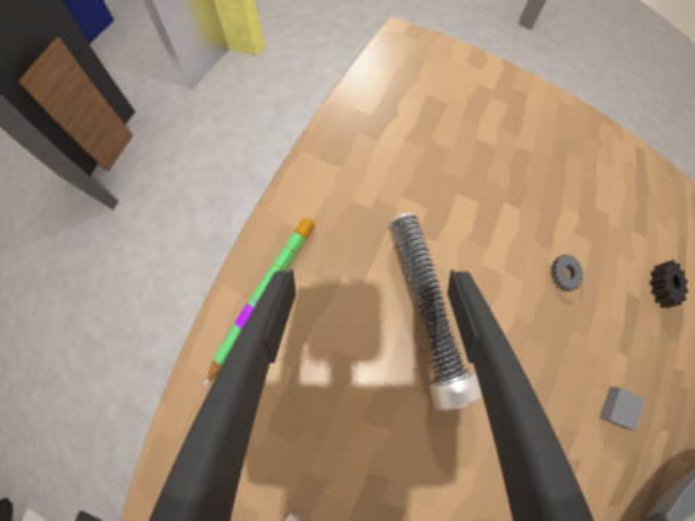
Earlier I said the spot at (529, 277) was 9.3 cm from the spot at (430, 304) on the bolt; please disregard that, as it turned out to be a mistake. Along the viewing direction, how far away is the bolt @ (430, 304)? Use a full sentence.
In camera coordinates, the bolt @ (430, 304) has a depth of 20.2 cm.

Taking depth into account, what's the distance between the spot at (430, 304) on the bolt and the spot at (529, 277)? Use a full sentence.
Going straight from the spot at (430, 304) on the bolt to the spot at (529, 277) covers 8.9 cm.

